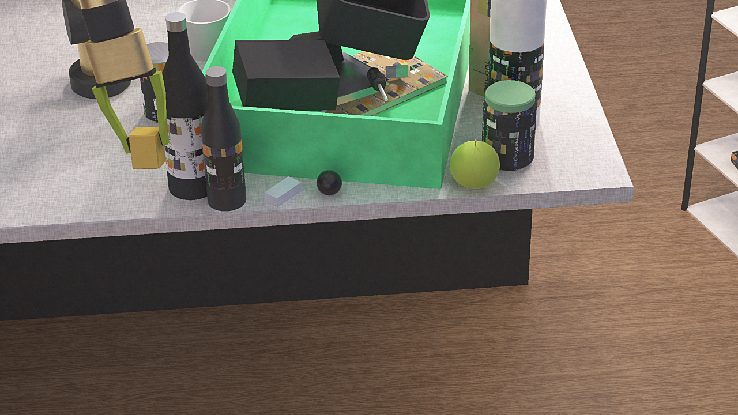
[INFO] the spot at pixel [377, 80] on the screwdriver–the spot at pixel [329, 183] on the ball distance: 0.21 metres.
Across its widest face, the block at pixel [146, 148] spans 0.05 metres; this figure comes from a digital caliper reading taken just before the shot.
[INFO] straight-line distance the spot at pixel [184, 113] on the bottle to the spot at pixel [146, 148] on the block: 0.12 metres.
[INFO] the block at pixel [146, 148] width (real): 0.05 metres.
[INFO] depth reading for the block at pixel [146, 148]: 2.23 metres.
